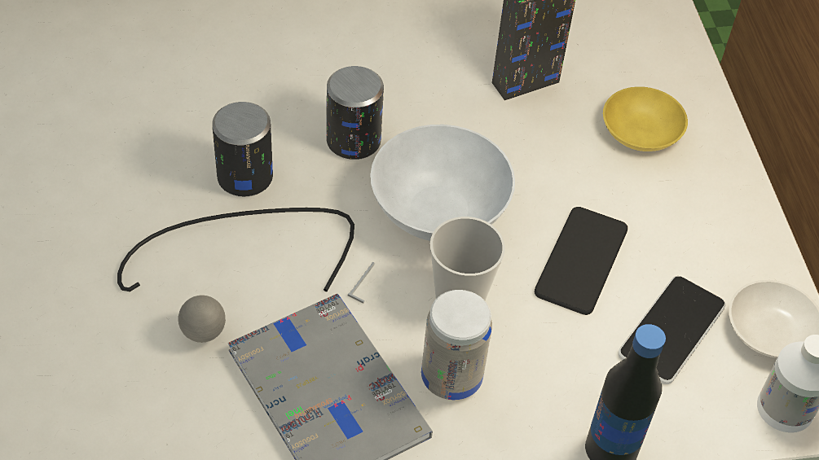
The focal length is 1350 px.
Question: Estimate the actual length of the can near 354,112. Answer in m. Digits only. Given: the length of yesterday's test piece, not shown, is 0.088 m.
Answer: 0.12

